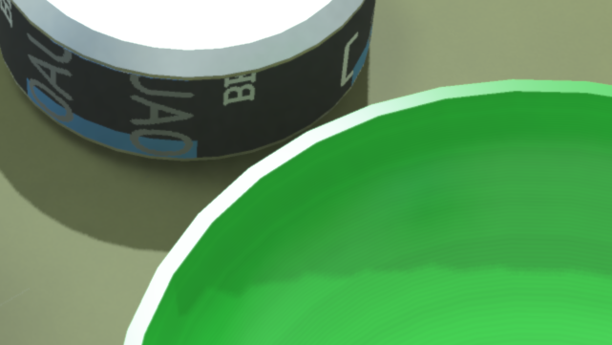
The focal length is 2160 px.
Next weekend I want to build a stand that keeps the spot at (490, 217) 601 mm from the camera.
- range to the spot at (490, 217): 437 mm
